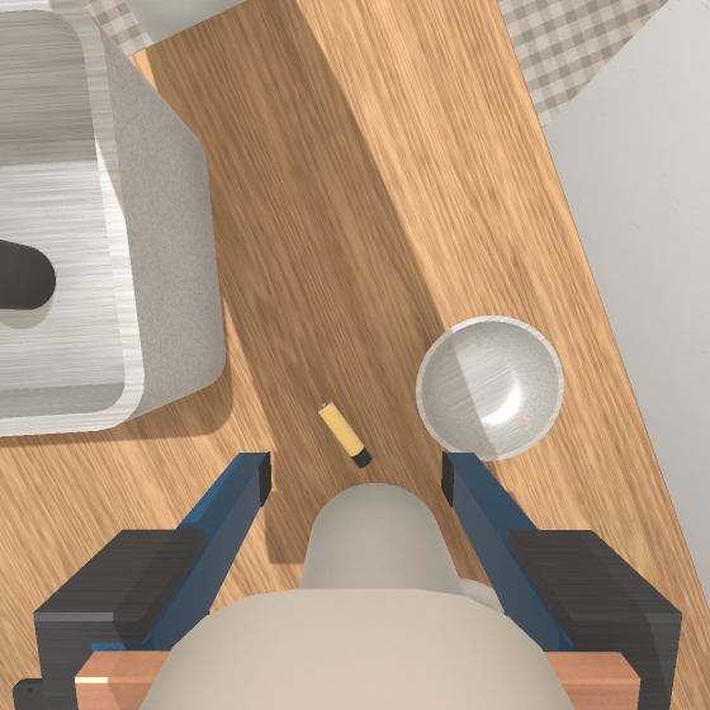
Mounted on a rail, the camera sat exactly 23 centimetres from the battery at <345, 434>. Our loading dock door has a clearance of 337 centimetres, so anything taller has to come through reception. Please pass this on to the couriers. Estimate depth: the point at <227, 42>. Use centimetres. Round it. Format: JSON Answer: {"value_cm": 22}
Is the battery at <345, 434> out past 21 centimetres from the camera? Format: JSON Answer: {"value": true}
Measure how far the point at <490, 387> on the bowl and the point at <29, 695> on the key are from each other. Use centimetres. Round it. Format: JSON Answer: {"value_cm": 42}
